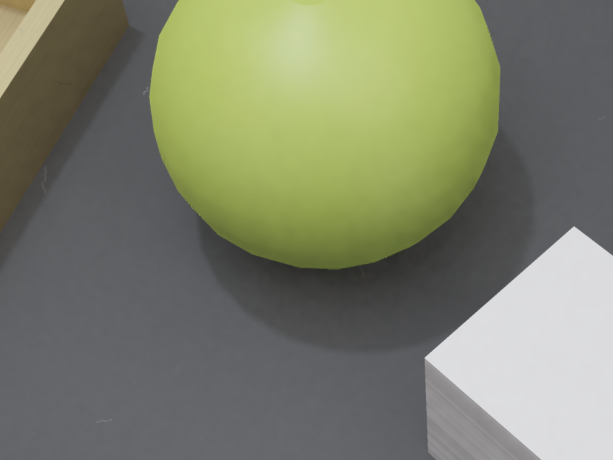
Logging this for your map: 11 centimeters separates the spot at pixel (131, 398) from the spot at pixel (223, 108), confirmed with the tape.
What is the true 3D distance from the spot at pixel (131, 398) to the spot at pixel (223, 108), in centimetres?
It's 11 cm, as stated.
